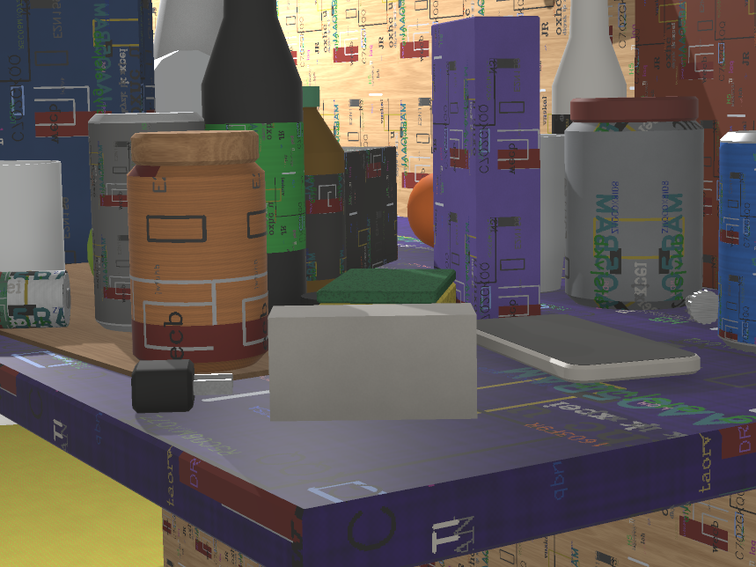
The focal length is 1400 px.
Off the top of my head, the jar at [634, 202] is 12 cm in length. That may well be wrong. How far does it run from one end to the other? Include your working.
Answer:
Distance: about 83.8 cm
Endpoints: (634, 97), (634, 309)
Apparent size = 309 - 97 = 212 px
True size = distance * apparent size / focal length = 83.8 * 212 / 1400 = 12.7 cm
